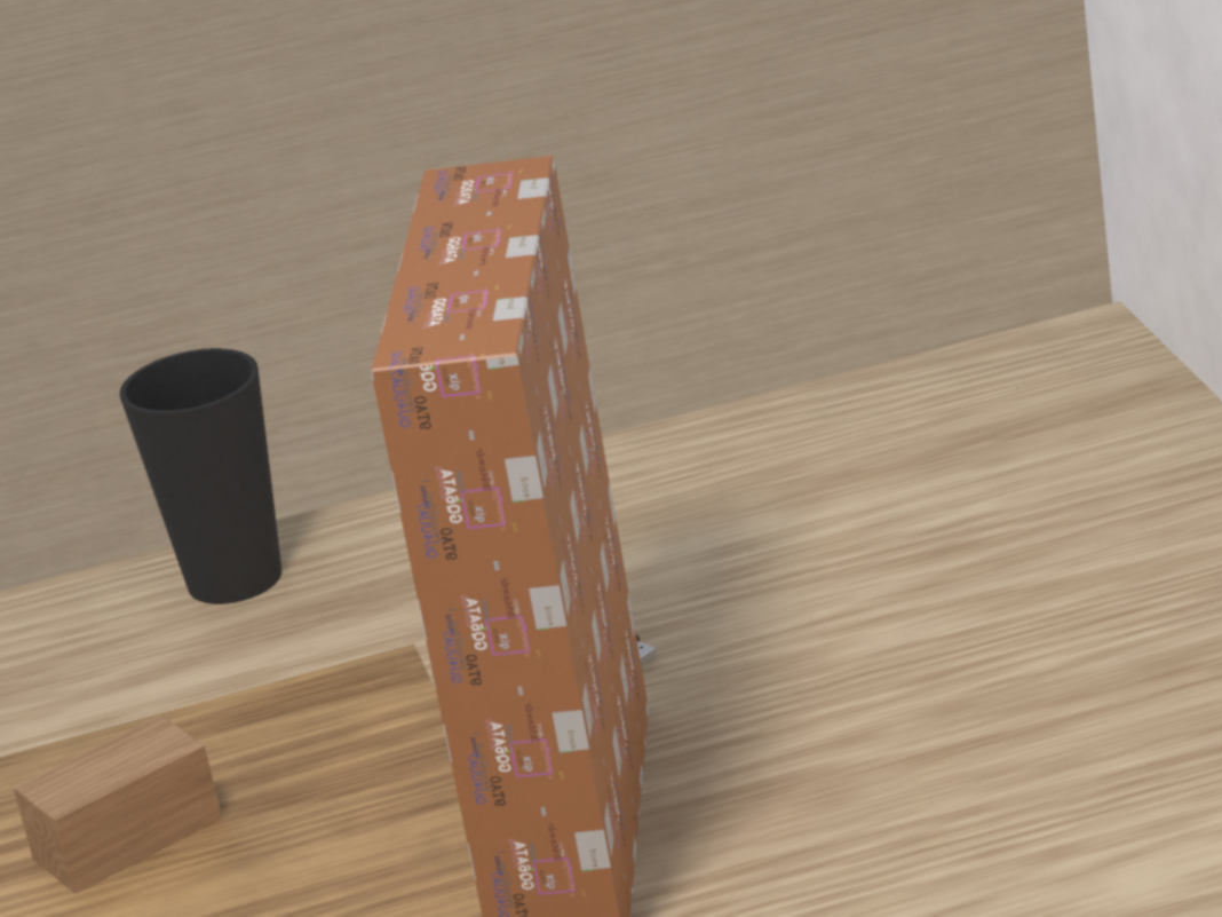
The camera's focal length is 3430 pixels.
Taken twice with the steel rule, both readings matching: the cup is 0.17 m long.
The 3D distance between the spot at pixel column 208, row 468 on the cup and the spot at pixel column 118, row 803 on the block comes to 0.3 m.
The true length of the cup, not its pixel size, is 0.17 m.
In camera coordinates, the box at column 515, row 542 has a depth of 1.77 m.
